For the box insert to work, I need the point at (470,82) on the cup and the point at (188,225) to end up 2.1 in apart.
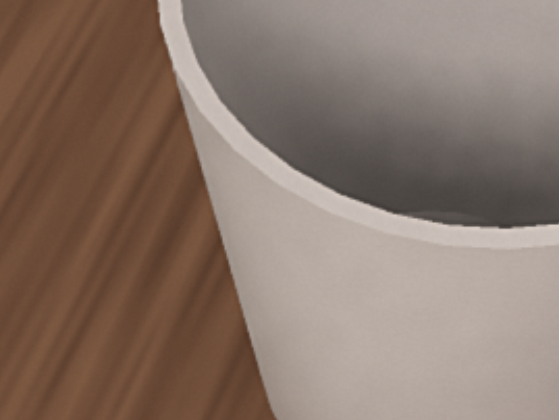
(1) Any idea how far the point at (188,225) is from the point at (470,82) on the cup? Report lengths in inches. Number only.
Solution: 2.4
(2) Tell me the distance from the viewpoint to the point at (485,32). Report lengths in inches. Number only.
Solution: 13.3
